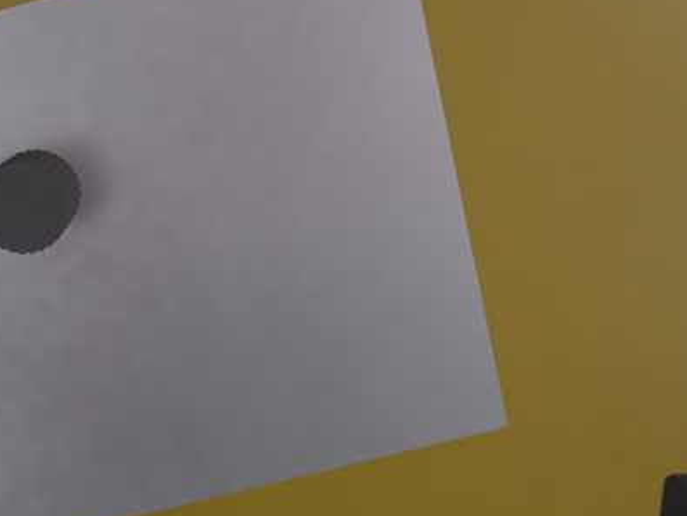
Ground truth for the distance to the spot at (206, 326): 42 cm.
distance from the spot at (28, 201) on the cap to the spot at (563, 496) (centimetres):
32.2
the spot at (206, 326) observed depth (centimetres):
42
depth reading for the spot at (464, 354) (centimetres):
44.3
